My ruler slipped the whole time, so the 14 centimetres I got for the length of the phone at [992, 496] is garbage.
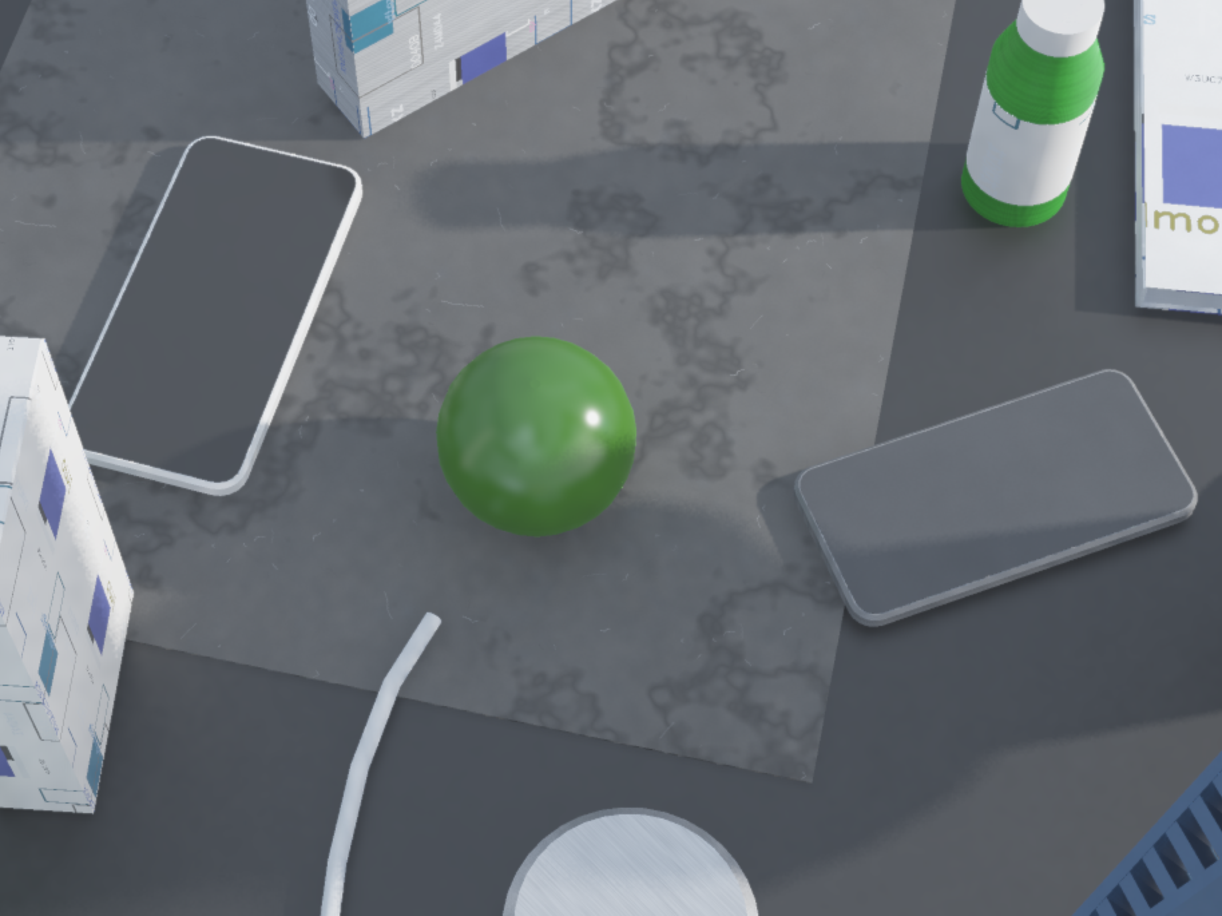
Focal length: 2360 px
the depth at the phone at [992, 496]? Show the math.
Real size ≈ 14.2 cm
Edges: (821, 554), (1163, 436)
Size in the image = sqrt((1163 - 821)^2 + (554 - 436)^2) = 362 px
Distance from the camera = focal length * real size / size in the image = 2360 * 14.2 / 362 = 92.6 cm
